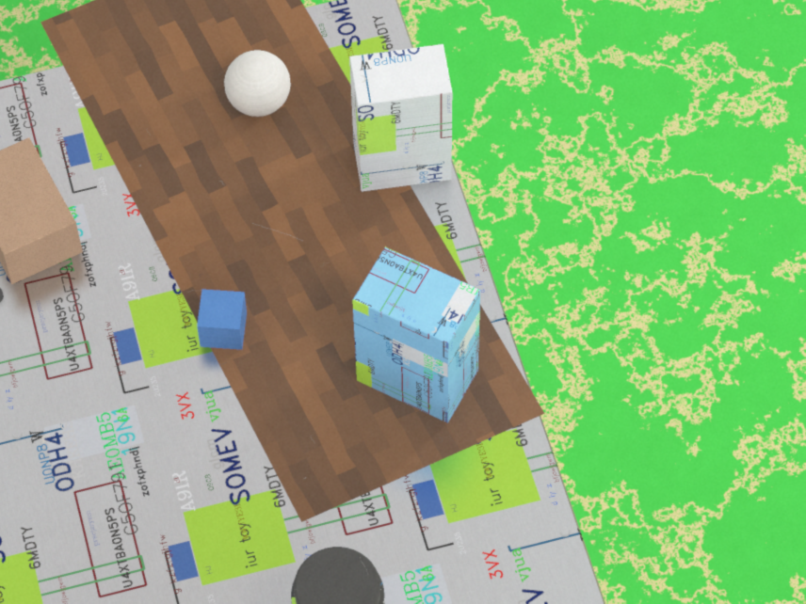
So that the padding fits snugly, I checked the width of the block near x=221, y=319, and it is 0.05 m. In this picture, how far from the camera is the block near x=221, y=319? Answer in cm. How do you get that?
True size = 5.0 cm (as stated)
Edges: (198, 317), (245, 321)
Size in the image = sqrt((245 - 198)**2 + (321 - 317)**2) = 47 px
Focal length ~ 2720 px
Distance from the camera = focal length * true size / size in the image = 2720 * 5.0 / 47 = 289.4 cm
